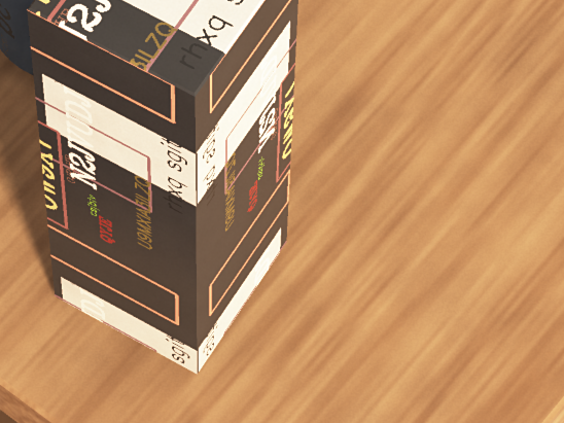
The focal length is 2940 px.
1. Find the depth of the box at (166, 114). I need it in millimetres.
about 1025 millimetres
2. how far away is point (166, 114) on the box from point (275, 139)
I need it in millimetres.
about 107 millimetres
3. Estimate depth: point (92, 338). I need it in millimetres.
about 1198 millimetres
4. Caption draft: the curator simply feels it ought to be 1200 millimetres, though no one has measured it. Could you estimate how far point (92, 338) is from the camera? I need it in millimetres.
about 1198 millimetres
